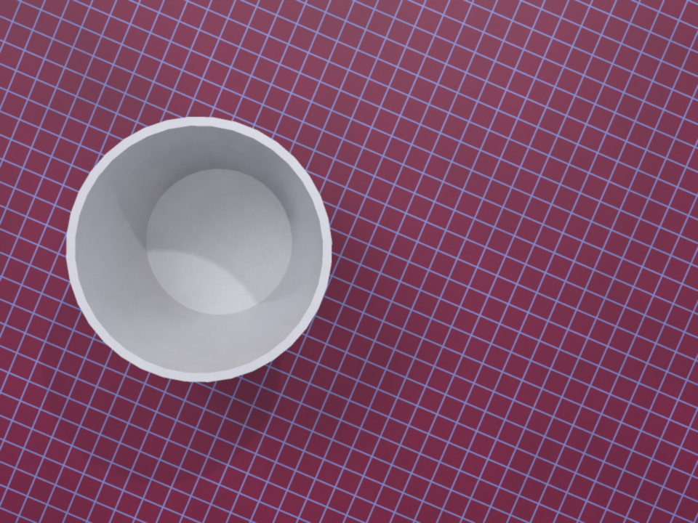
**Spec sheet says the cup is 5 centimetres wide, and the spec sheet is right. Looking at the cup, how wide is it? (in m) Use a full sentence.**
Edge to edge, the cup spans 0.05 m.

